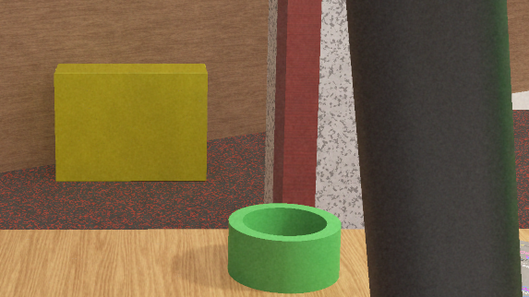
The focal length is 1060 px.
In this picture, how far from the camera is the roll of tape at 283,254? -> roughly 0.914 metres
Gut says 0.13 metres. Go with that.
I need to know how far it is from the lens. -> roughly 0.914 metres
